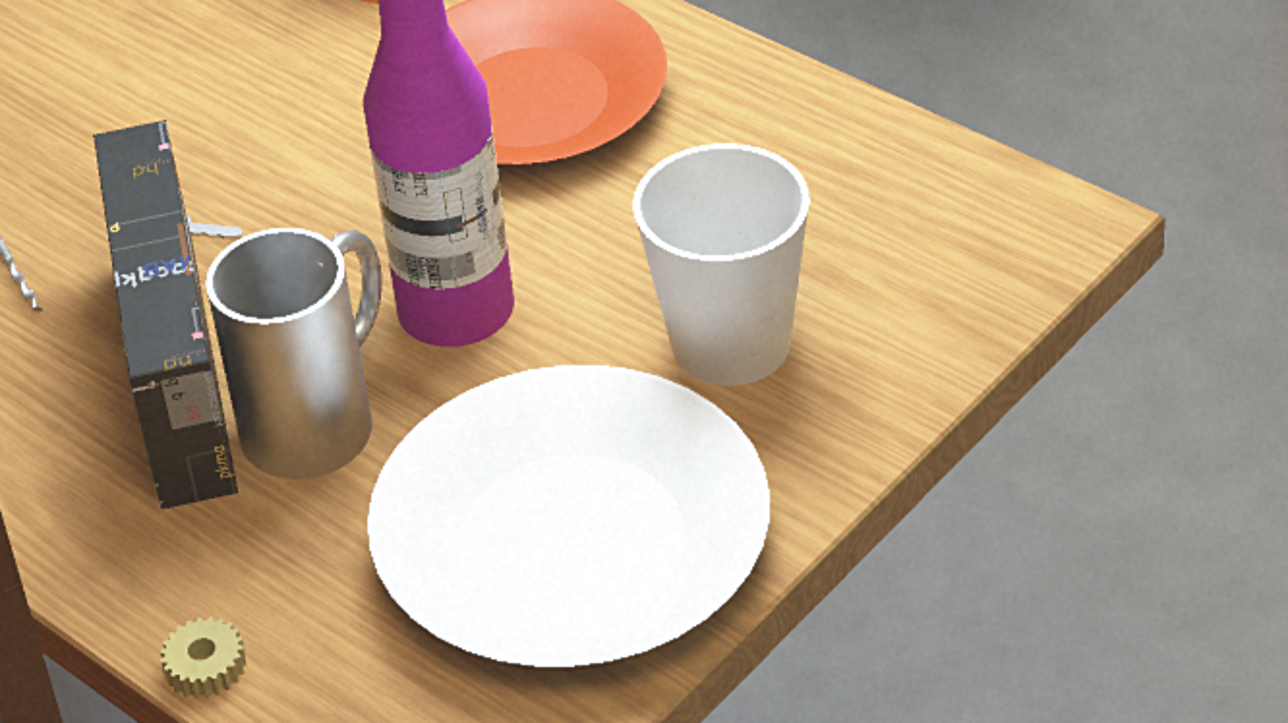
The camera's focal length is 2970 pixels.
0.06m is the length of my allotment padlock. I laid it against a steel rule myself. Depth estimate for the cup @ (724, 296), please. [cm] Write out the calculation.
Physical size ≈ 11.5 cm
Edges: (721, 145), (721, 383)
Size in the image = 383 − 145 = 238 px
Depth = focal length × physical size ÷ size in the image = 2970 × 11.5 ÷ 238 = 143.5 cm
